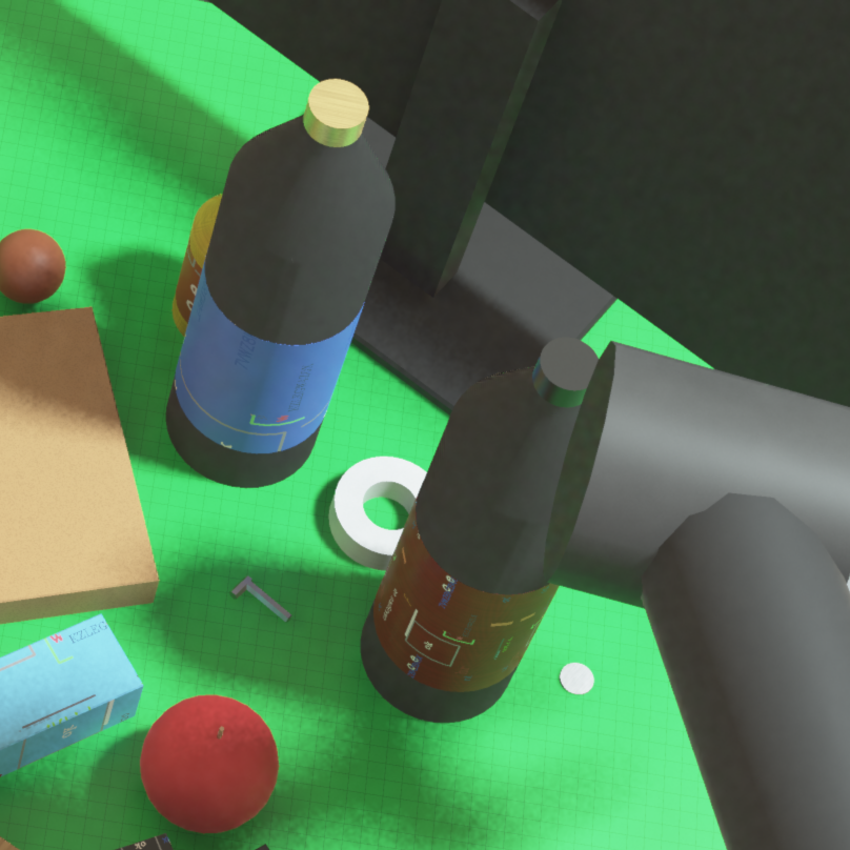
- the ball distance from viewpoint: 5.9 ft
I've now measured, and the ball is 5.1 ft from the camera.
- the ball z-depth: 5.1 ft
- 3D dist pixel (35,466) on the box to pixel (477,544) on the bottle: 0.8 ft
